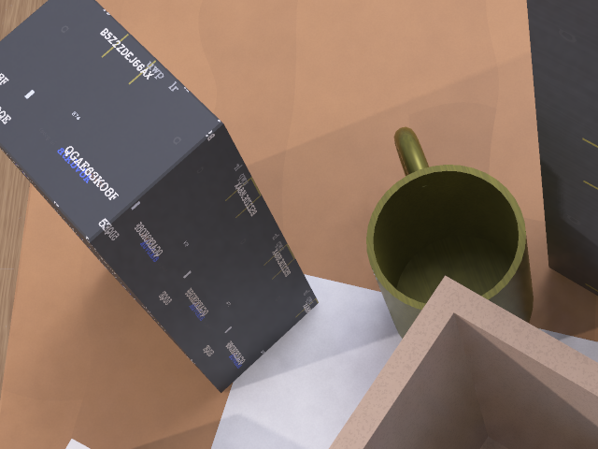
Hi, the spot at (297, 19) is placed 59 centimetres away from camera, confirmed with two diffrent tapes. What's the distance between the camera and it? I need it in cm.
59 centimetres
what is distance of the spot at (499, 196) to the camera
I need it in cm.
around 47.9 centimetres
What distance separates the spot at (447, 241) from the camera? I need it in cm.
around 53.3 centimetres
